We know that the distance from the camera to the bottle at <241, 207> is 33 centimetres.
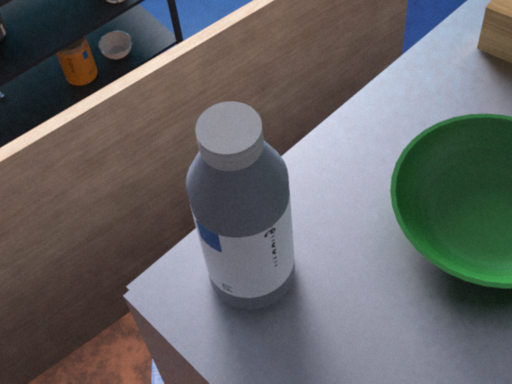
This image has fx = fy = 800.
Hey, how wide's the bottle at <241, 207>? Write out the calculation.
Distance: about 33.0 cm (your figure)
Edges: (193, 216), (289, 193)
Size in pixels = sqrt((289 - 193)^2 + (216 - 193)^2) = 99 px
Physical size = distance * size in pixels / focal length = 33.0 * 99 / 800 = 4.1 cm
